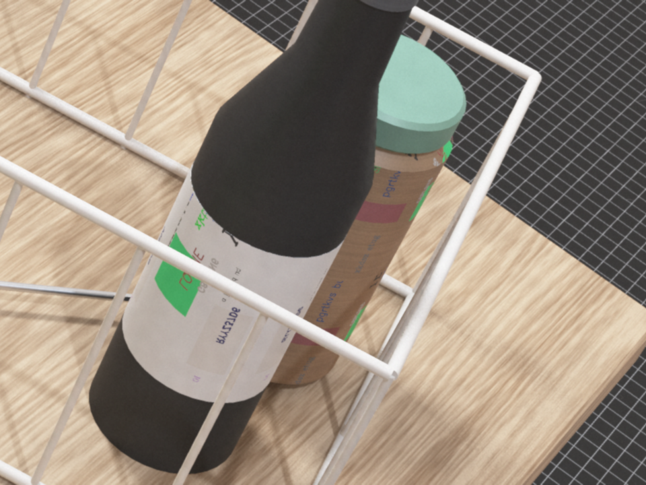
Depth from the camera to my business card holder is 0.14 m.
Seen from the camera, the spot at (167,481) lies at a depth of 0.941 m.
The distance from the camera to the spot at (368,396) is 0.906 m.
